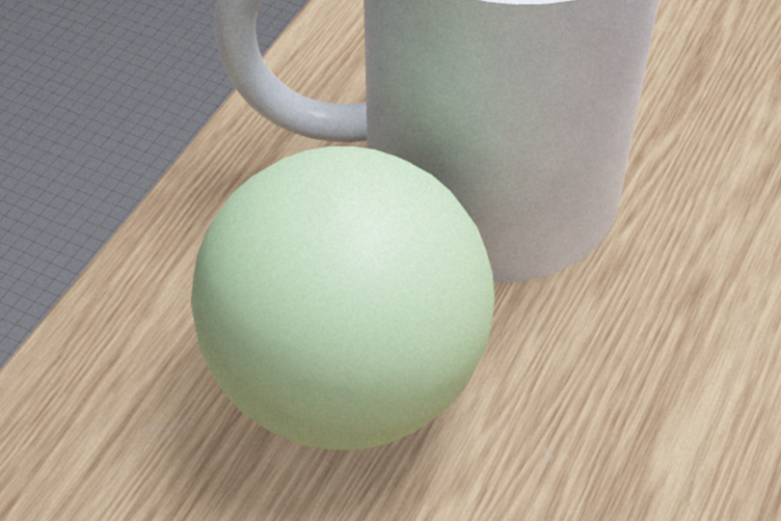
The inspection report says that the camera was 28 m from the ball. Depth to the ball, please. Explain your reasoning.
28 m can't be right, so I'll go by the picture.
Physical size ≈ 6.4 cm
Opposite edges: (208, 228), (475, 368)
Apparent size = √((475 − 208)² + (368 − 228)²) = 301 px
Focal length ≈ 1330 px
Depth = focal length × physical size / apparent size = 1330 × 6.4 / 301 = 28.3 cm
